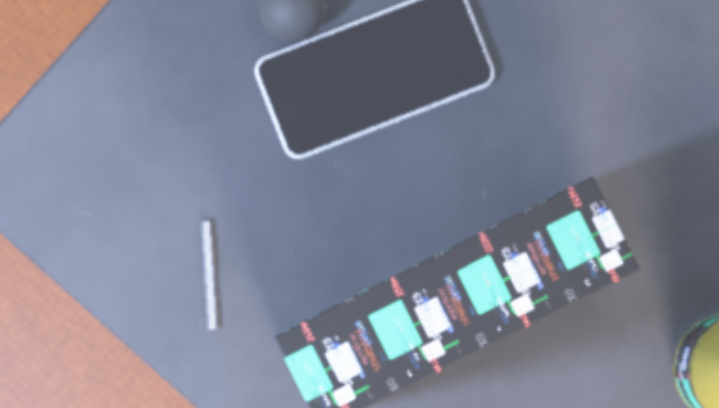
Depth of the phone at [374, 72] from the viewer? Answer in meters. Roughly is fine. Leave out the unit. 2.3
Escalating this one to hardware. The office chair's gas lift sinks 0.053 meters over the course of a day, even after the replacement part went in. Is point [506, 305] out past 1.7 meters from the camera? yes
